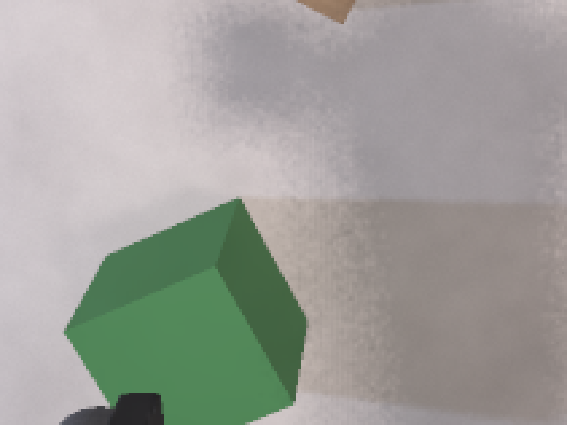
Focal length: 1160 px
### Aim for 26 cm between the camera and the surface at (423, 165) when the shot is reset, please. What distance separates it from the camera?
about 39.2 cm

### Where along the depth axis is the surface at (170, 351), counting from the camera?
about 36.9 cm

